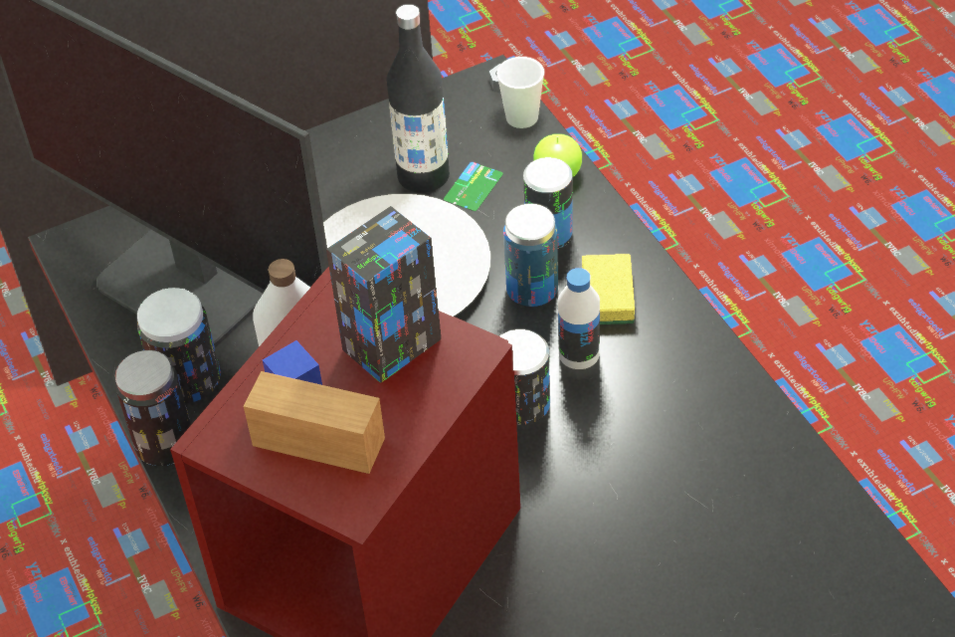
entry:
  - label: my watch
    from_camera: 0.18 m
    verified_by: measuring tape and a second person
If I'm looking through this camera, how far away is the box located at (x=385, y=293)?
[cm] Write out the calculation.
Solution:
Physical size: about 10.8 cm
Opposite edges: (335, 302), (435, 286)
Apparent size = sqrt((435 - 335)^2 + (302 - 286)^2) = 101 px
Focal length: about 1790 px
Depth = focal length * physical size / apparent size = 1790 * 10.8 / 101 = 191.4 cm
